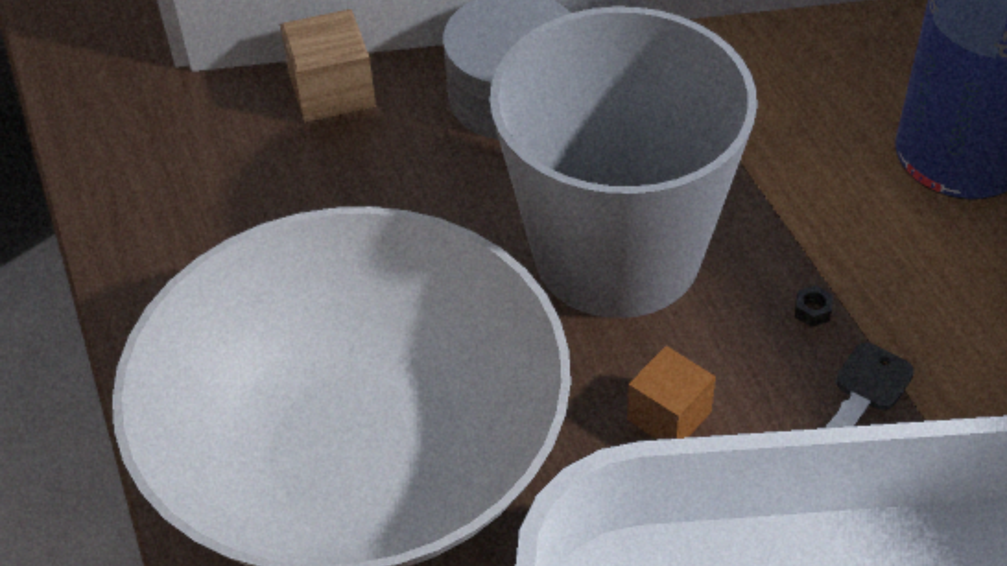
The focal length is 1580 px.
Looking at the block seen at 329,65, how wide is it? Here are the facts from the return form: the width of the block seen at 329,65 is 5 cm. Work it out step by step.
Physical span = 5.0 cm (as stated)
So the width is 5.0 cm.
